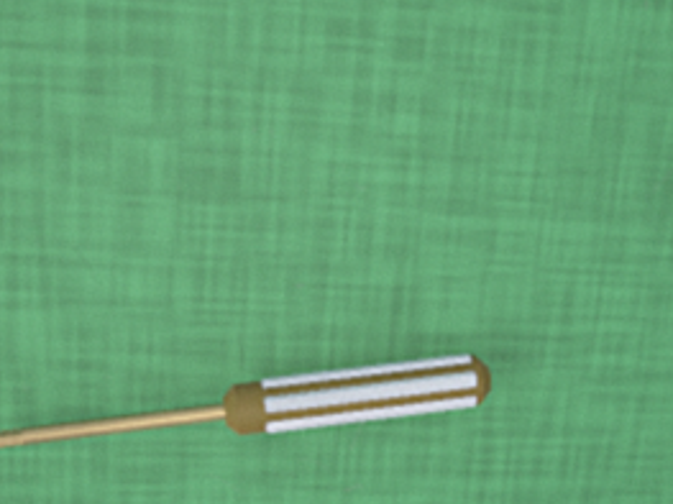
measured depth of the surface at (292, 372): 254mm.
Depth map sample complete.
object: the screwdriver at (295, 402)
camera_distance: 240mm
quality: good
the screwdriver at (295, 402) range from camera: 240mm.
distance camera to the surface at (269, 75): 238mm.
